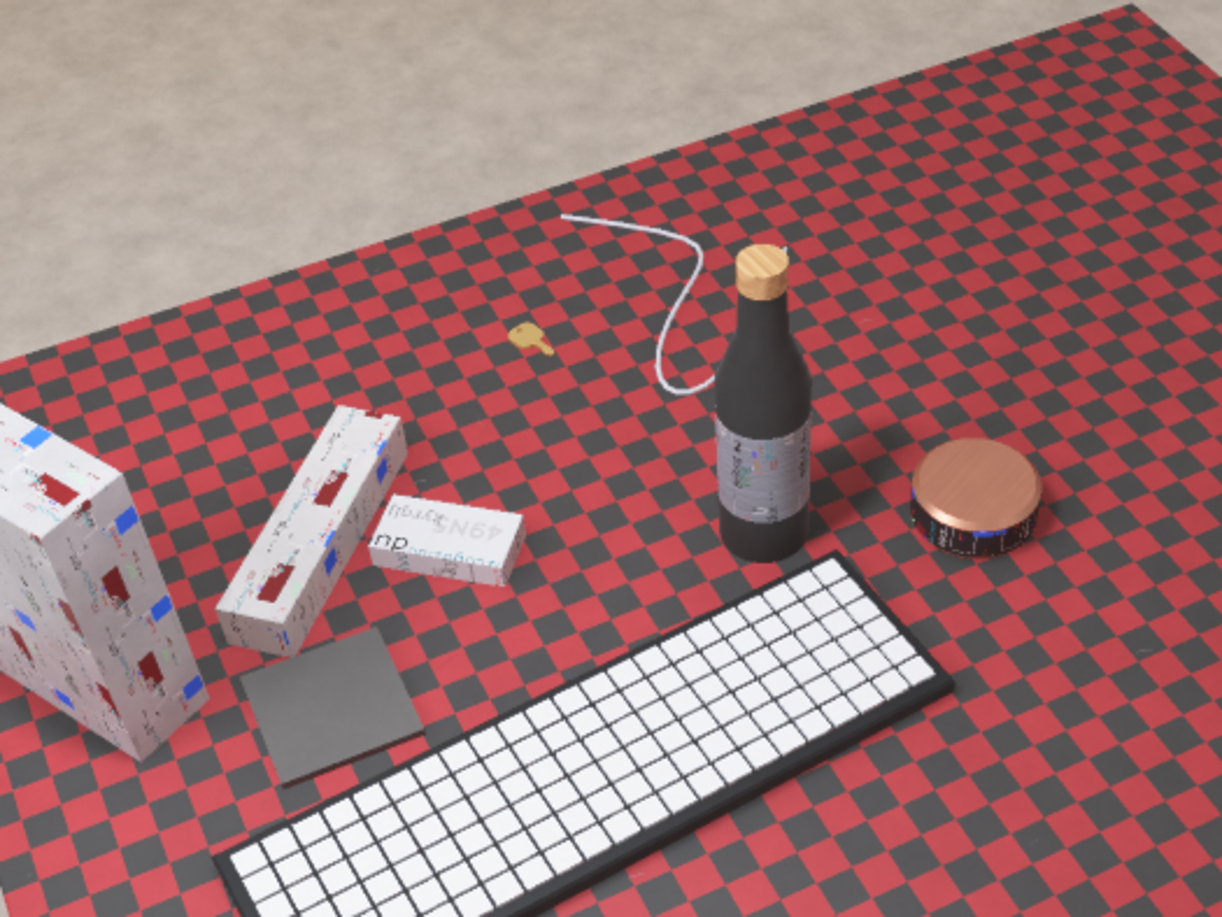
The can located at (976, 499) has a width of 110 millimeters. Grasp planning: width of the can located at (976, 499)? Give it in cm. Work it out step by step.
Real size = 11.0 cm (given)
So the width is 11.0 cm.
